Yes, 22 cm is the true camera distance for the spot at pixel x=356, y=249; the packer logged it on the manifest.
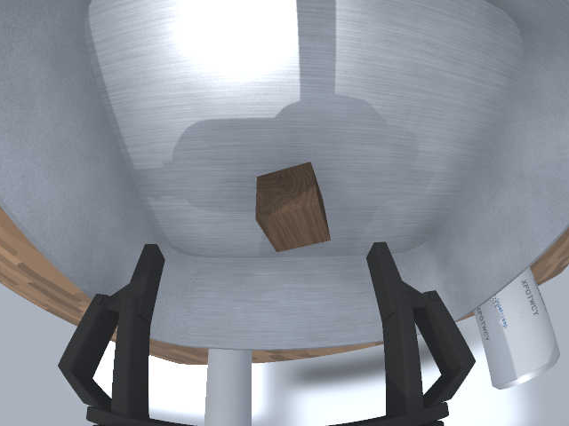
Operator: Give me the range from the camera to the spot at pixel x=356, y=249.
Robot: 22 cm
